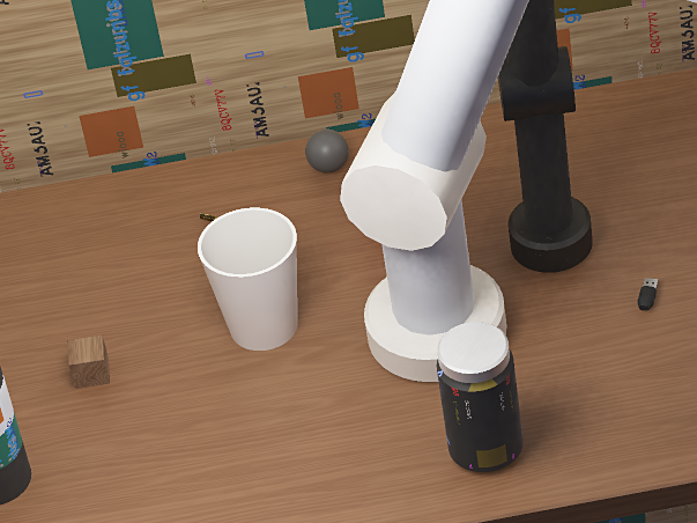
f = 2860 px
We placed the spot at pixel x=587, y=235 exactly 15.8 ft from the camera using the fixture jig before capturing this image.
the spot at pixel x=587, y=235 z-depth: 15.8 ft
